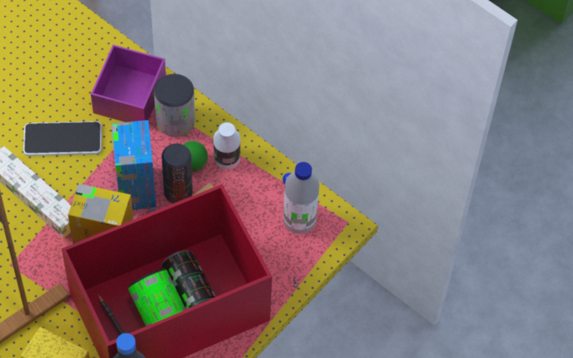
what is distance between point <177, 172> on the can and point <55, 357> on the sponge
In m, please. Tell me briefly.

About 0.39 meters.

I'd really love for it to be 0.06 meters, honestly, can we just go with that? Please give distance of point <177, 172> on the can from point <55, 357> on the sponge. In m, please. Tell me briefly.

0.39 meters

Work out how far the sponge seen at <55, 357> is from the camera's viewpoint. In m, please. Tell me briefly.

It's 2.76 meters away.

